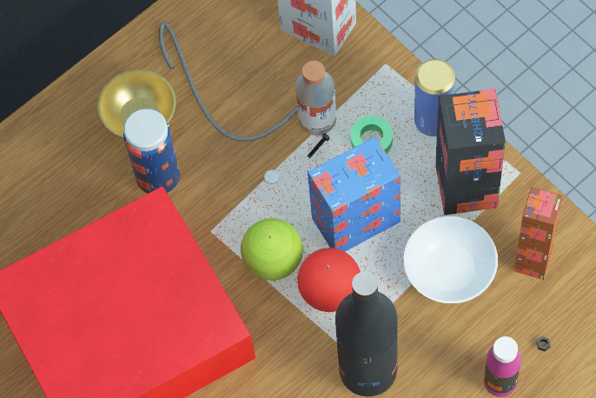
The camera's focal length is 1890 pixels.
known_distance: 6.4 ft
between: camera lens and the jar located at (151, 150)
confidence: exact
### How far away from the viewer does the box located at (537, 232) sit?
6.2 ft

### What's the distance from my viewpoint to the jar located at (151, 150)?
6.4 ft

